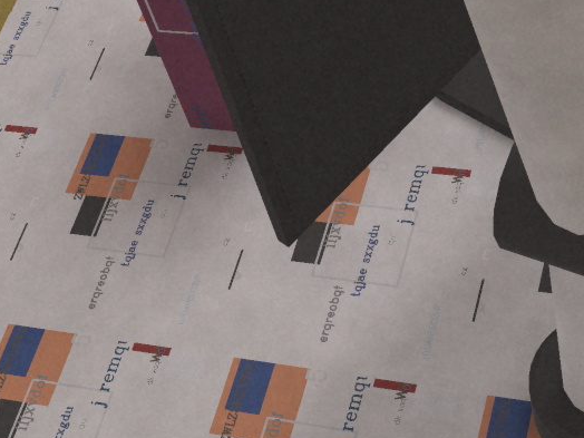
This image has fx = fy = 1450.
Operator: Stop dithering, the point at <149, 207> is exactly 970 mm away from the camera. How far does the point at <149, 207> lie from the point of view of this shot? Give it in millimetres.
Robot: 970 mm
